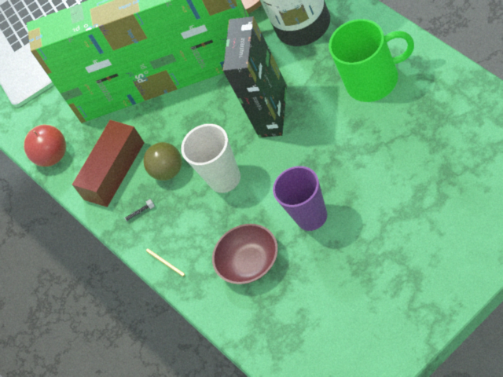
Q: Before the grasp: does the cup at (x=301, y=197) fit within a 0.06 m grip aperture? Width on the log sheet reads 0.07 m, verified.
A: No
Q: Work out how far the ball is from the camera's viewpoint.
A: 2.55 m
